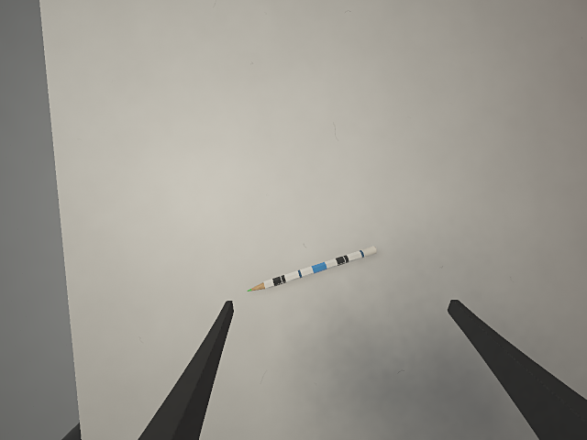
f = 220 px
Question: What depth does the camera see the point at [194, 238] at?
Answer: 21 centimeters.

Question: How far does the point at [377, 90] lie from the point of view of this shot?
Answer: 23 centimeters.

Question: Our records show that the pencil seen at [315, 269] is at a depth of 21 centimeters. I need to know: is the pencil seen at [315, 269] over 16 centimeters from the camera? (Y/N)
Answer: Y.

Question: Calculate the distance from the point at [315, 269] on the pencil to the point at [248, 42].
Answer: 24 centimeters.

